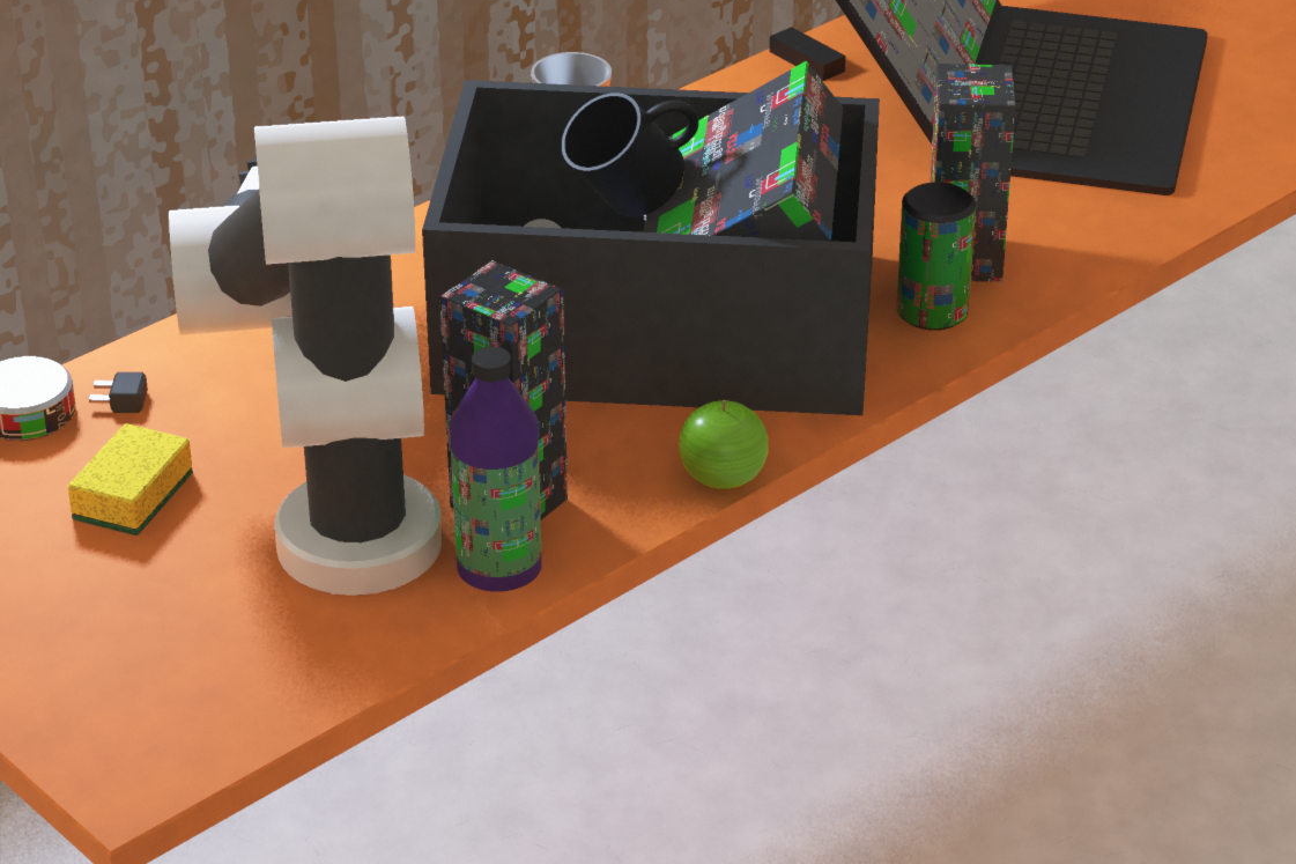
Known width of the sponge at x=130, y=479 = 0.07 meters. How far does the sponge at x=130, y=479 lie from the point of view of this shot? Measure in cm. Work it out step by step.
Real size: about 7.0 cm (your figure)
Endpoints: (100, 452), (162, 507)
Size in the image = sqrt((162 - 100)^2 + (507 - 452)^2) = 83 px
Focal length: about 3090 px
Depth = focal length * real size / size in the image = 3090 * 7.0 / 83 = 260.6 cm
